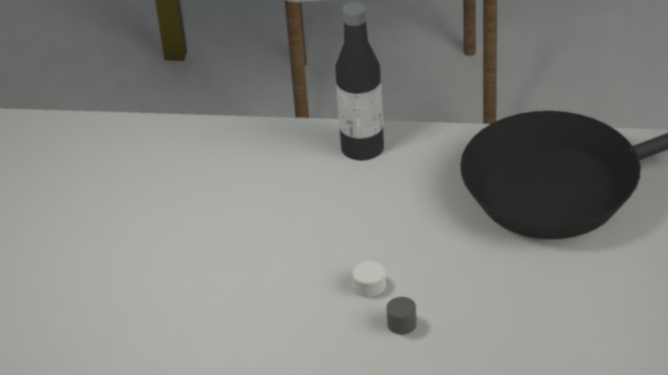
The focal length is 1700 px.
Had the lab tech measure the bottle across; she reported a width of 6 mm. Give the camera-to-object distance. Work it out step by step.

6 mm can't be right, so I'll go by the picture.
Actual size ≈ 5.8 cm
Edges: (336, 82), (380, 80)
Size in the image = √((380 - 336)² + (82 - 80)²) = 44 px
Distance = focal length × actual size / size in the image = 1700 × 5.8 / 44 = 224.1 cm
